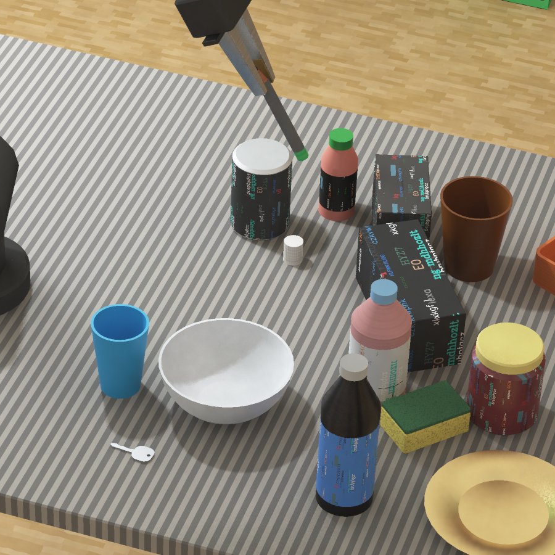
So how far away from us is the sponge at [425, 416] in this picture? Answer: approx. 2.74m
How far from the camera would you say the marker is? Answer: approx. 2.75m
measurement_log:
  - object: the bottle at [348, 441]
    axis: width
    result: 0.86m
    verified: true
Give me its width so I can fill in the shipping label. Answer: About 0.06m, going by the photo. Is 0.86m a typo?
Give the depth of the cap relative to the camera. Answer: approx. 2.98m
